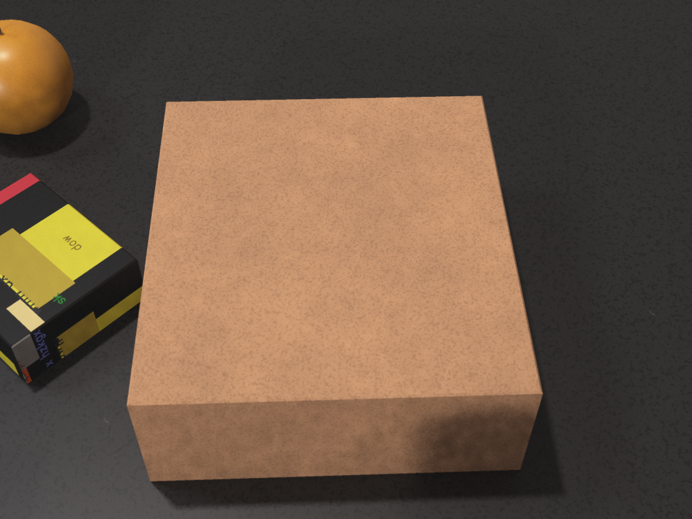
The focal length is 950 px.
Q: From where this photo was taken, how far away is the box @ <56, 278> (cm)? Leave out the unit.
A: 42.9
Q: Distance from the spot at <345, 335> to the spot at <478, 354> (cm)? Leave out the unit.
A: 5.2
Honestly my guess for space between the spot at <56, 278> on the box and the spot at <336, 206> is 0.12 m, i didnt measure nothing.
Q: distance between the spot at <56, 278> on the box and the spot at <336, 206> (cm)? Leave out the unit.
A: 13.1
